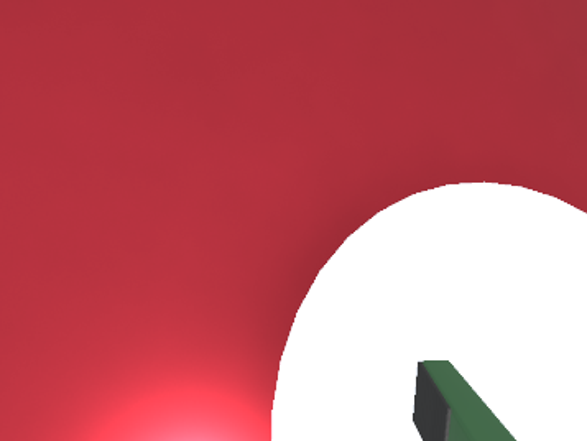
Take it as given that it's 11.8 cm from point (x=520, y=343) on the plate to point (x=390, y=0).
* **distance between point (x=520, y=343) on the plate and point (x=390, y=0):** 11.8 cm
